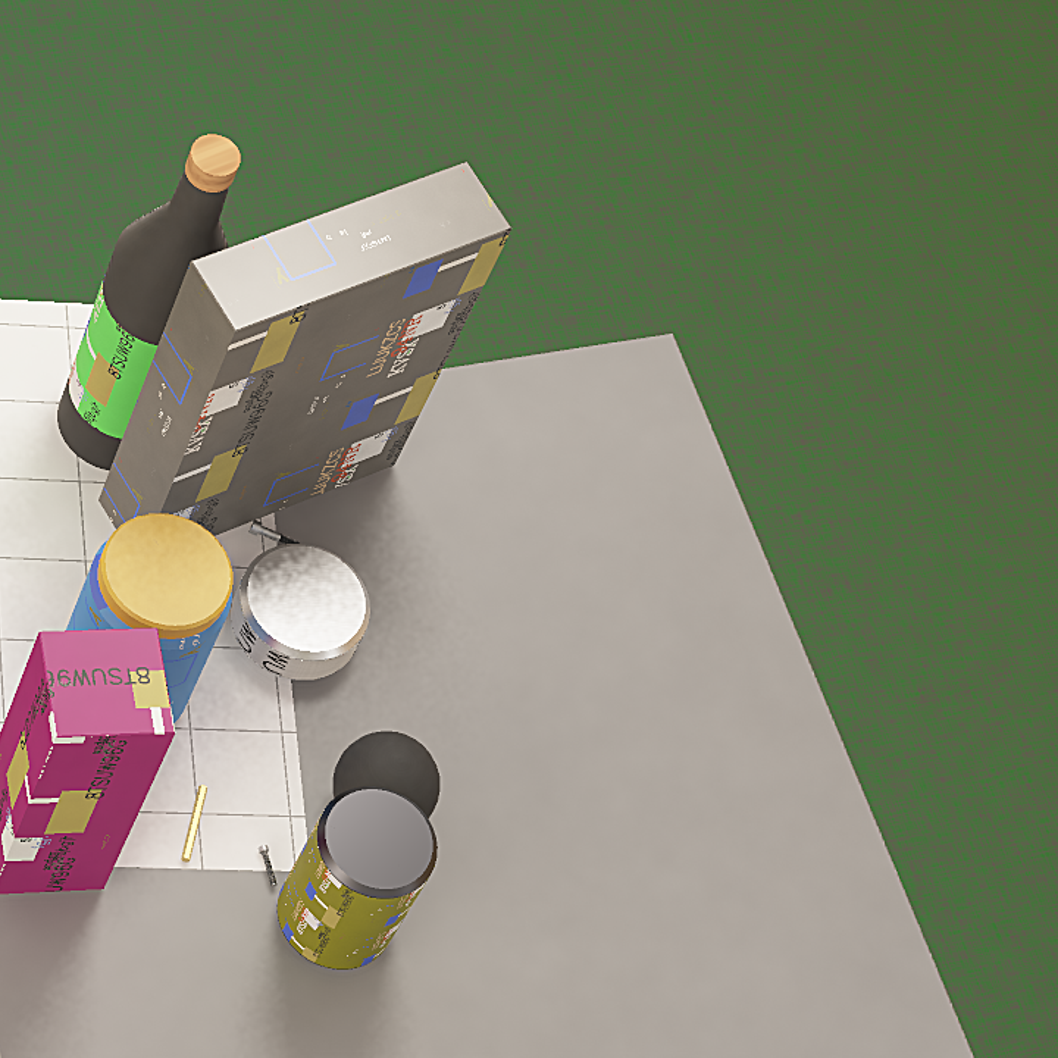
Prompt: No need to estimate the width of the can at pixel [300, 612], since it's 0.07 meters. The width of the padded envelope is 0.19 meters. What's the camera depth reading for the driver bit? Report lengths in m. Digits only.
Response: 2.13

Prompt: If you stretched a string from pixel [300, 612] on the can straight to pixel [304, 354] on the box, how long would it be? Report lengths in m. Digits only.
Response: 0.16

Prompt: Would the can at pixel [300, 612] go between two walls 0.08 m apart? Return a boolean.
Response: true

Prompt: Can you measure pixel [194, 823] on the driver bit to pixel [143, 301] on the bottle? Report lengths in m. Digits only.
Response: 0.27

